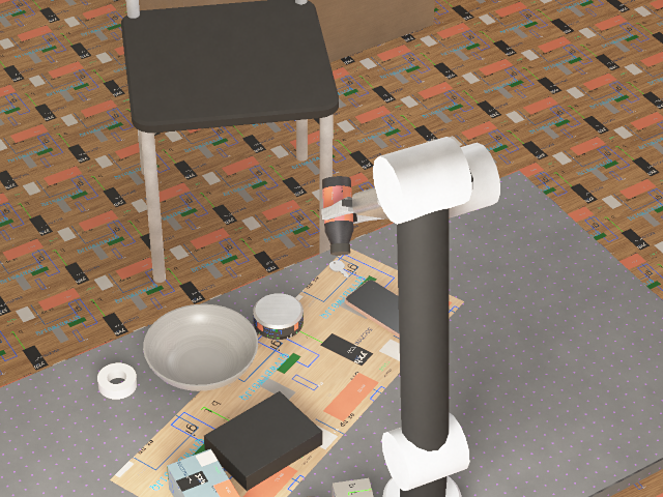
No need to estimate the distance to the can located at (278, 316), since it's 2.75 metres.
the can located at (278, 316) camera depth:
2.75 metres.
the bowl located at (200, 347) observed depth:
2.74 metres.
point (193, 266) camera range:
3.74 metres.
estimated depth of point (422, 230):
2.14 metres.
